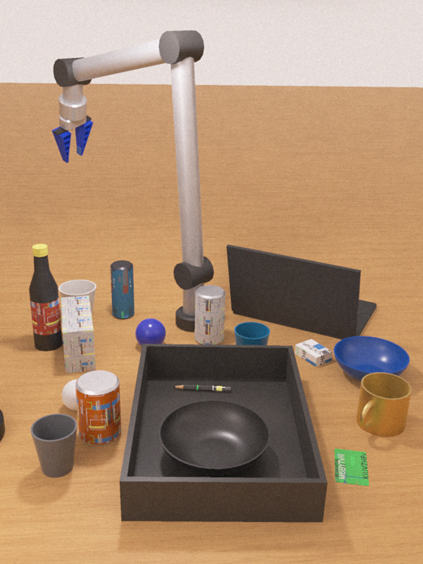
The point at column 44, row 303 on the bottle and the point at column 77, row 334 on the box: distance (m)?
Approx. 0.119 m
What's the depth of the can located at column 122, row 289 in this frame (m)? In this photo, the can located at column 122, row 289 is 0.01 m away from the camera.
0.01 m can't be right. It looks like about 1.526 m.
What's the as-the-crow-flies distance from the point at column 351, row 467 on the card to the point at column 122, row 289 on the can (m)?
Approx. 0.683 m
